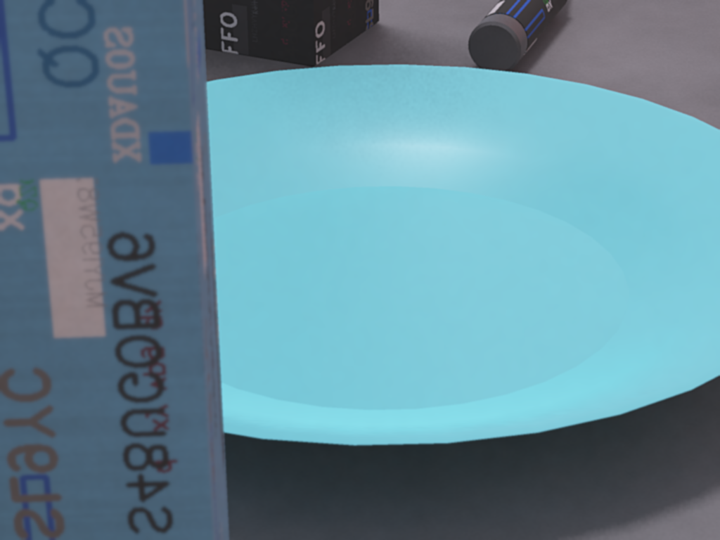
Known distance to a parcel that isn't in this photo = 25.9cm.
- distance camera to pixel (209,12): 70.3cm.
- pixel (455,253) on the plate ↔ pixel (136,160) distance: 30.2cm.
